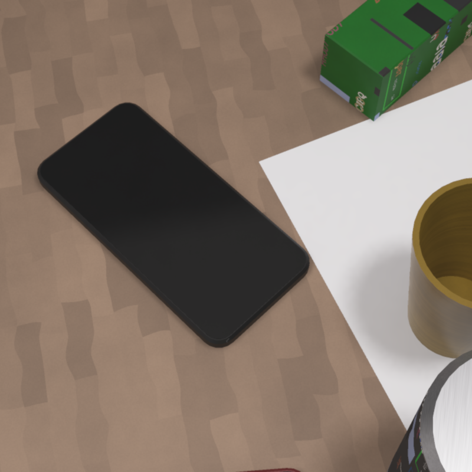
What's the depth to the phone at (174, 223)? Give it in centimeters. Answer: 50.4 centimeters
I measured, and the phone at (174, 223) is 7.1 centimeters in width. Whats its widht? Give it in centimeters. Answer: 7.1 centimeters
